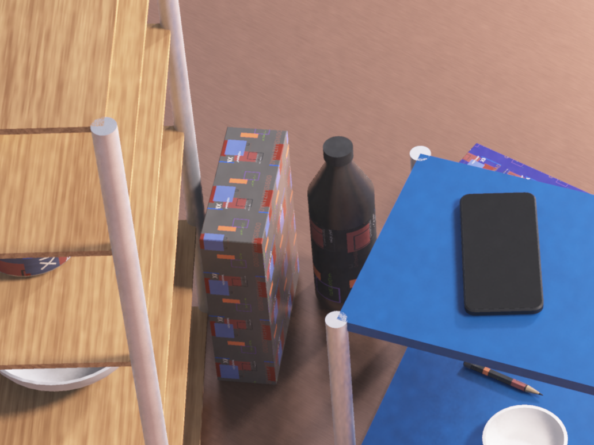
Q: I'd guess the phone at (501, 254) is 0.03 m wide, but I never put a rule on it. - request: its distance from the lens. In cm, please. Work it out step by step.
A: Physical size ≈ 7.1 cm
Opposite edges: (462, 255), (539, 252)
Size in pixels = √((539 − 462)² + (255 − 252)²) = 77 px
Focal length ≈ 2340 px
Distance from the camera = focal length × physical size / size in pixels = 2340 × 7.1 / 77 = 215.8 cm
